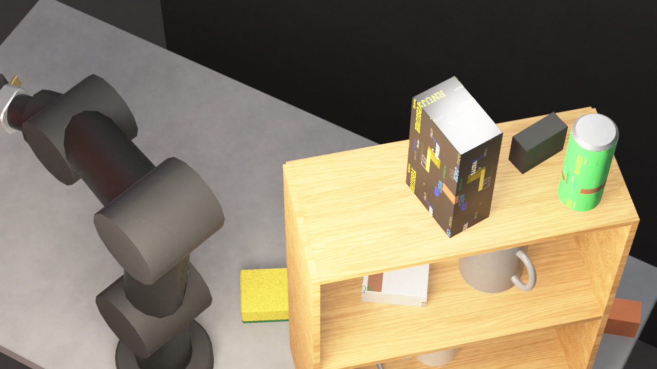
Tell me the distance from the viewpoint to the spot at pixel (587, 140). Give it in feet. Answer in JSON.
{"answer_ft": 5.6}
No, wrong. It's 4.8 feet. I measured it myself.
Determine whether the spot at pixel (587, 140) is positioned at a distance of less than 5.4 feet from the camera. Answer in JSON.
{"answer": true}
